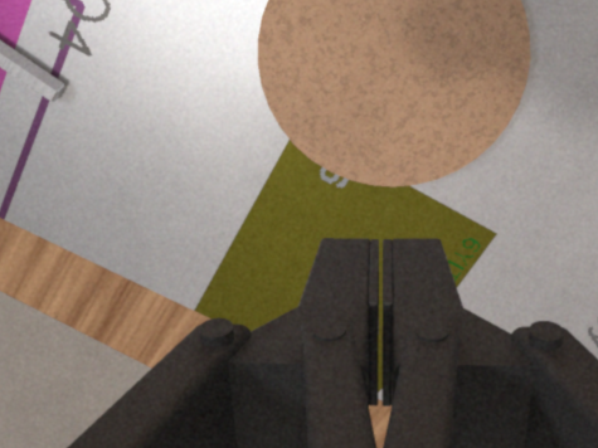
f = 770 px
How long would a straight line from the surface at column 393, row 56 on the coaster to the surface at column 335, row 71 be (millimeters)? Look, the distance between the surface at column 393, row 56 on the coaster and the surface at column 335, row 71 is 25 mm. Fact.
25
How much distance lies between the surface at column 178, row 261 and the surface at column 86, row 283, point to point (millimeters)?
51
